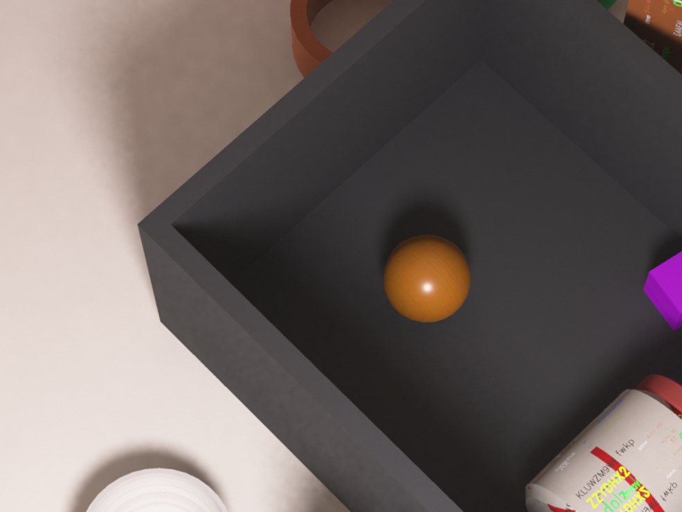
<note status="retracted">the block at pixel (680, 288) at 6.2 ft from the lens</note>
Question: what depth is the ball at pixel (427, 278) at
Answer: 4.7 ft

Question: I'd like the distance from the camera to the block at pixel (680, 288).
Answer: 4.8 ft

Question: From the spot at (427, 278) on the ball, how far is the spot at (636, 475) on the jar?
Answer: 0.6 ft

